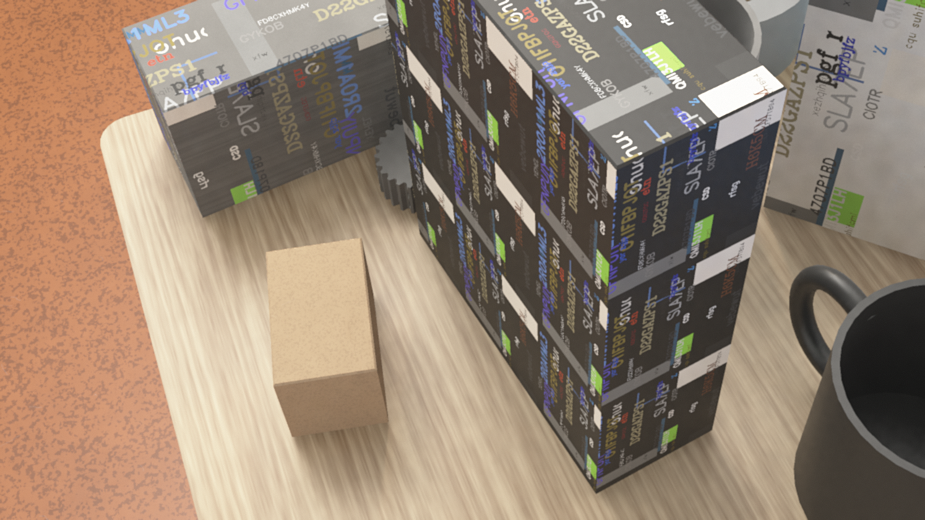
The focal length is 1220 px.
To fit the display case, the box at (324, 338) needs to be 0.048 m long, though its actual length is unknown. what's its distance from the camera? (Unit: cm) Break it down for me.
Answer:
Physical size ≈ 8.1 cm
Endpoints: (312, 245), (334, 430)
Size in pixels = √((334 - 312)² + (430 - 245)²) = 186 px
Distance from the camera = focal length · physical size / size in pixels = 1220 · 8.1 / 186 = 53.1 cm
